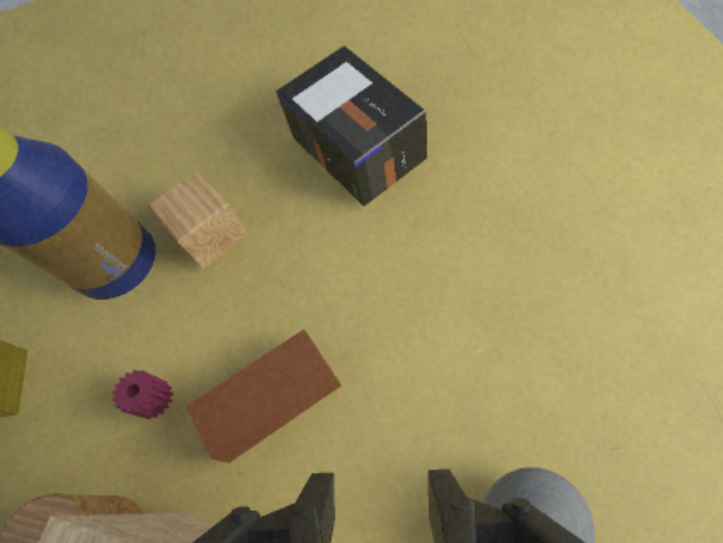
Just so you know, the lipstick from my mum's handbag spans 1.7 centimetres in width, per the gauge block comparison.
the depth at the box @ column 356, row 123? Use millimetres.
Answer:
~263 mm
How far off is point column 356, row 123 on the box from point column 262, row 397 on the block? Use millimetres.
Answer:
~147 mm
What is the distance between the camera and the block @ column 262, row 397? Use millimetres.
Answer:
~225 mm
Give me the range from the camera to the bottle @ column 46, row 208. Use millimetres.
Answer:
~220 mm
